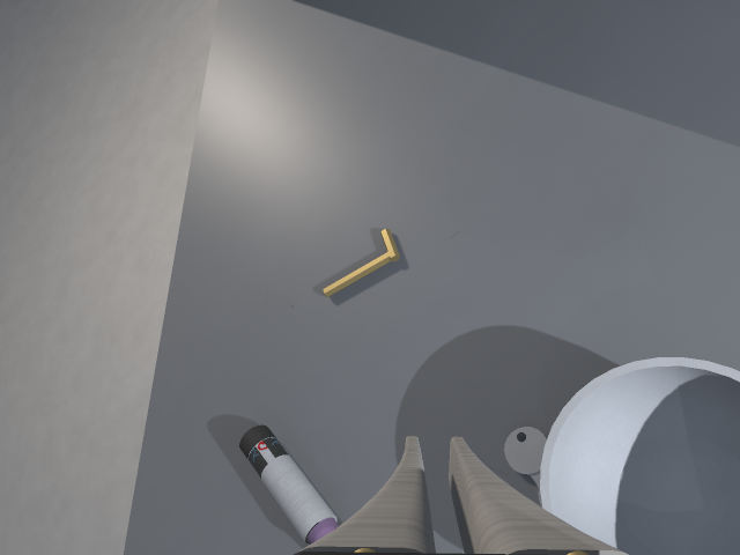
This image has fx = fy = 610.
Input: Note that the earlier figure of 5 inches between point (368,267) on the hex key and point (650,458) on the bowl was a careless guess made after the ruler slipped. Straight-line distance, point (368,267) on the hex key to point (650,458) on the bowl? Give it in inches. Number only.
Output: 6
